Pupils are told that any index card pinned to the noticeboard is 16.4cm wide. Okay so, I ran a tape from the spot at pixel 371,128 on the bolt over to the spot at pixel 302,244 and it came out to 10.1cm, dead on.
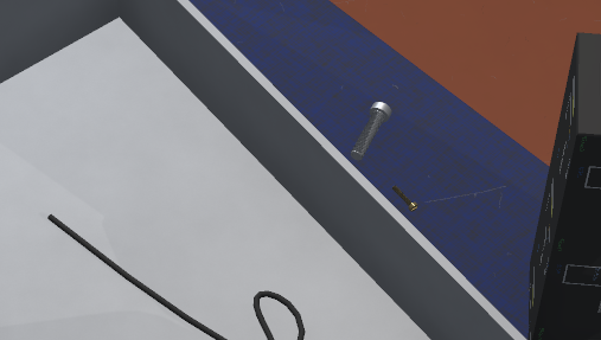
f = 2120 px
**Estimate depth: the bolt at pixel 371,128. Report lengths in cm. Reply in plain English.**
The bolt at pixel 371,128 has a depth from the camera of 141cm.

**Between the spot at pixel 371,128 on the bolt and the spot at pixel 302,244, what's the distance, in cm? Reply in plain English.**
A string stretched from the spot at pixel 371,128 on the bolt to the spot at pixel 302,244 would measure 10.1cm.

